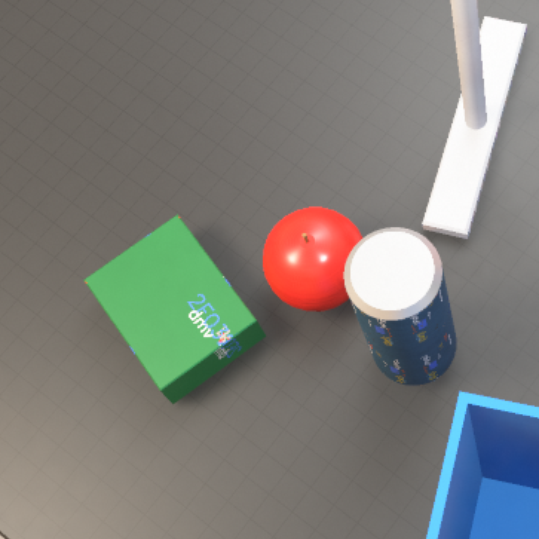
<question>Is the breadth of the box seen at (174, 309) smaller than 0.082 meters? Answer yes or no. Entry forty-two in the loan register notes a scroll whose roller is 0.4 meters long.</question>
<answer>Yes</answer>
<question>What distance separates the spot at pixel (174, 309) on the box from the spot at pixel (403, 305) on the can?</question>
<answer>About 0.187 meters</answer>
